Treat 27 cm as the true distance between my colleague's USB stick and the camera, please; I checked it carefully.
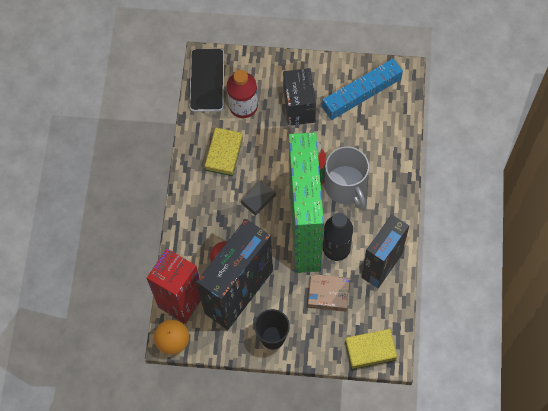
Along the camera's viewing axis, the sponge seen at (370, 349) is 228 cm out.
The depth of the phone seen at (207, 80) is 254 cm.
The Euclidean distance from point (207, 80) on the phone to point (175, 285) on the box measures 58 cm.
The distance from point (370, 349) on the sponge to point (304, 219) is 34 cm.
